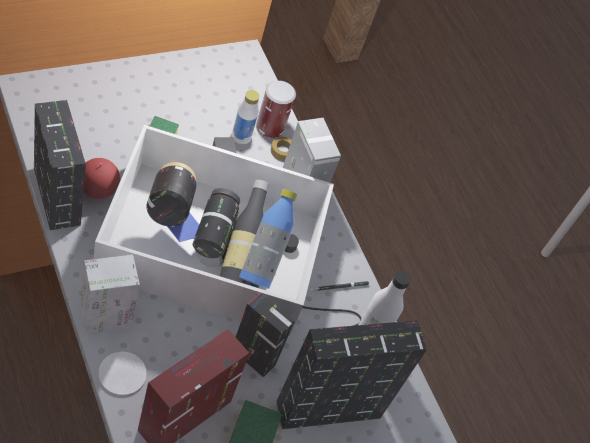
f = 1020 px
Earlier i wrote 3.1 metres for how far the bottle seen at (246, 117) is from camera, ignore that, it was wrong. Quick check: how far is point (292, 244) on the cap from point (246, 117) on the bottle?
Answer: 0.3 metres.
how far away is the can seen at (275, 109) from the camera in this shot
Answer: 2.18 metres.
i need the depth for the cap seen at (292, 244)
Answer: 2.07 metres.
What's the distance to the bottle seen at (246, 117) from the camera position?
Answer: 2.16 metres.
